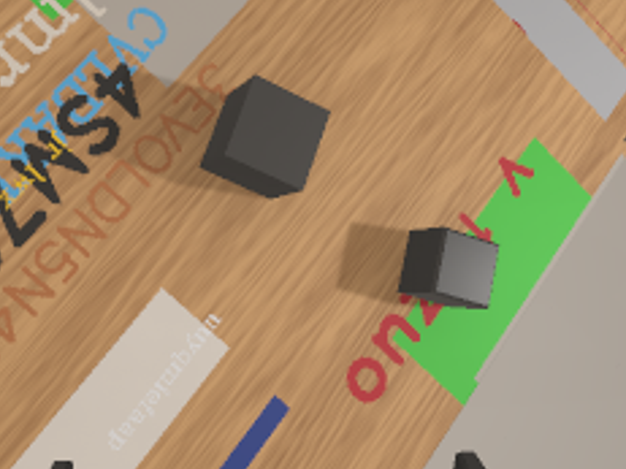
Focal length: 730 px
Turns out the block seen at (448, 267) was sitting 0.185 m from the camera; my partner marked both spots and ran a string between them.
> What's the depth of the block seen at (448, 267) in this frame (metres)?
Using the given value, 0.185 m.
